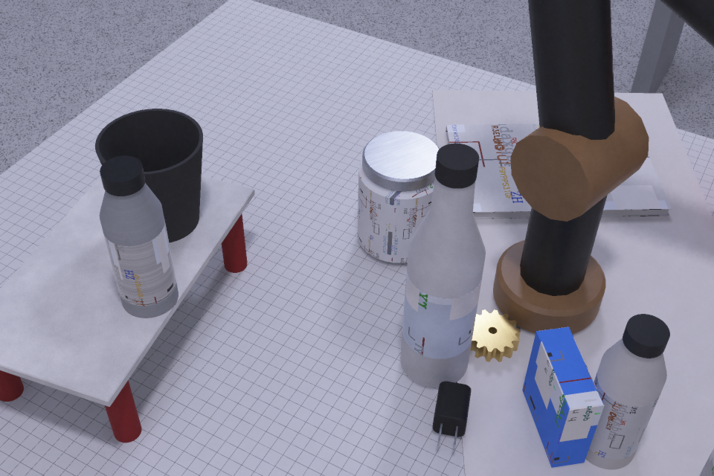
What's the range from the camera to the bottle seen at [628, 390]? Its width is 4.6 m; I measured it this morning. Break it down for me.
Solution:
4.6 m can't be right, so I'll go by the picture.
Real size ≈ 4.6 cm
Opposite edges: (595, 379), (656, 403)
Size in pixels = sqrt((656 - 595)^2 + (403 - 379)^2) = 66 px
Focal length ≈ 880 px
Depth = focal length * real size / size in pixels = 880 * 4.6 / 66 = 61.3 cm
